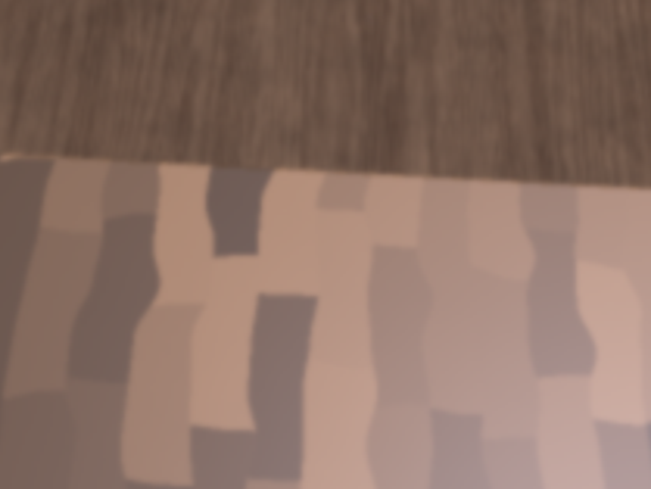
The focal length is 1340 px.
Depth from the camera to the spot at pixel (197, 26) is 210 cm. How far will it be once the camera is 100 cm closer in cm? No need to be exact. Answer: It works out to 110 cm.
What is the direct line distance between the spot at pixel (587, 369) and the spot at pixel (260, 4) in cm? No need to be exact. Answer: I get 189 cm.
